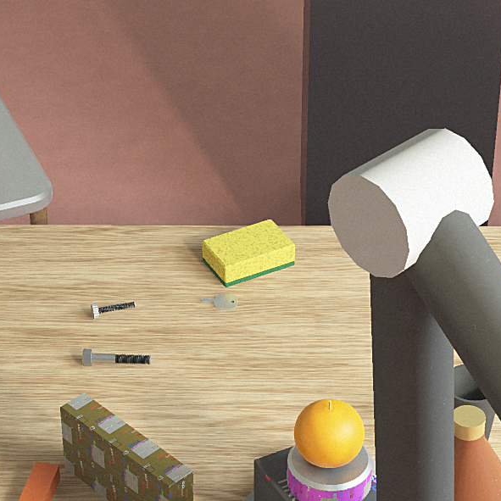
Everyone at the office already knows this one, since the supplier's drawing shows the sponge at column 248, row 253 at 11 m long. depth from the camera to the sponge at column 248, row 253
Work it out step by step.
11 m can't be right, so I'll go by the picture.
Actual size ≈ 10.7 cm
Opposite edges: (208, 266), (289, 240)
Size in pixels = √((289 - 208)² + (266 - 240)²) = 85 px
Focal length ≈ 1940 px
Distance from the camera = focal length · actual size / size in pixels = 1940 · 10.7 / 85 = 244.2 cm
